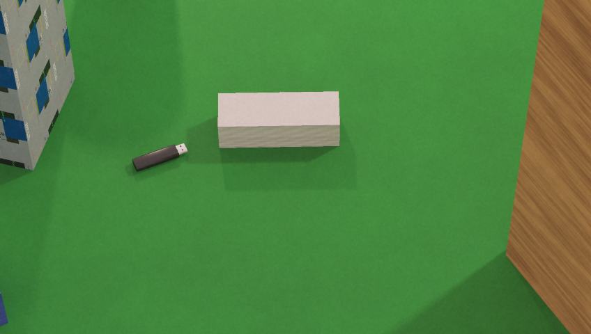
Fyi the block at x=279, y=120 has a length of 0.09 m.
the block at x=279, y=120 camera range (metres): 1.36
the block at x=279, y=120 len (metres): 0.09
